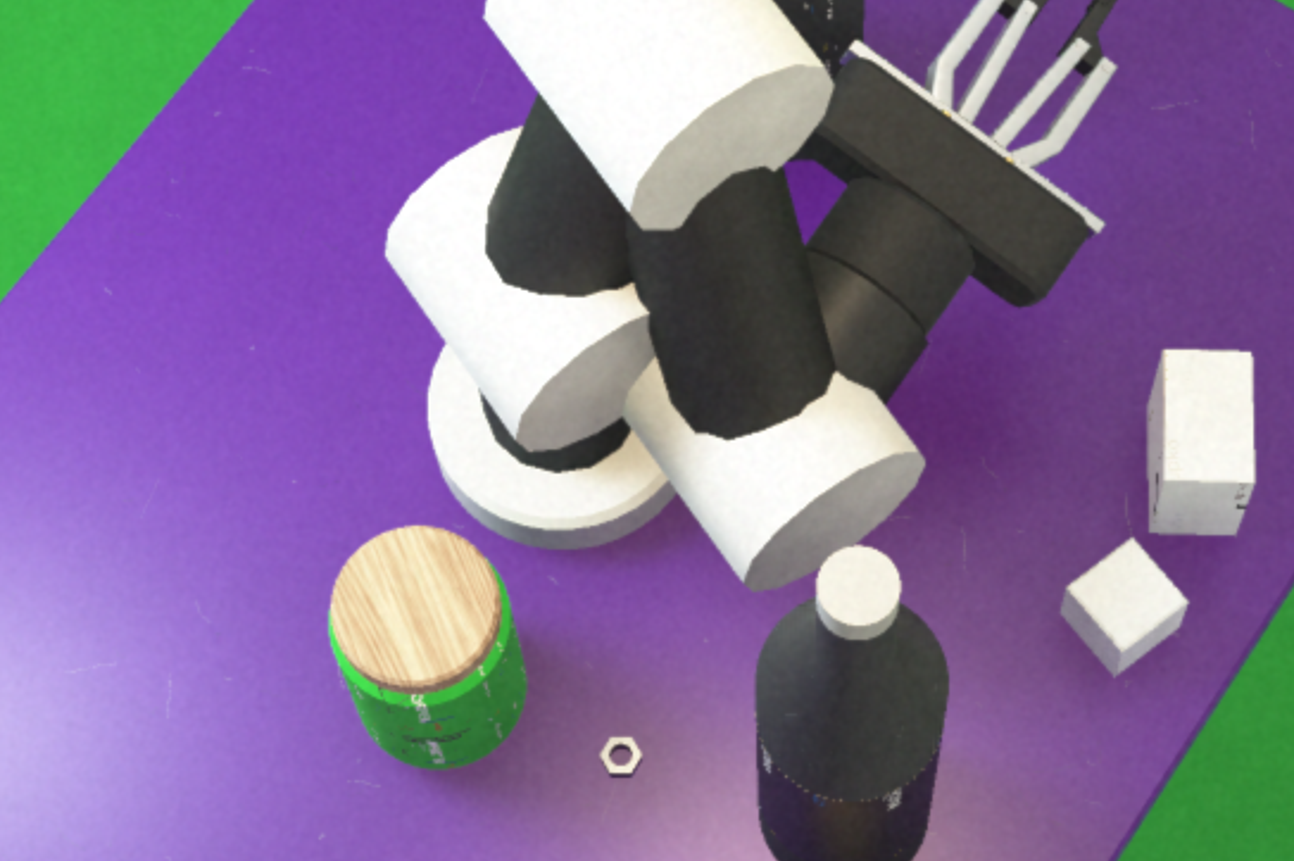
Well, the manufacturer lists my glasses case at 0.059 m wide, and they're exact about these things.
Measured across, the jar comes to 0.07 m.
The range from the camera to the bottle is 1.24 m.
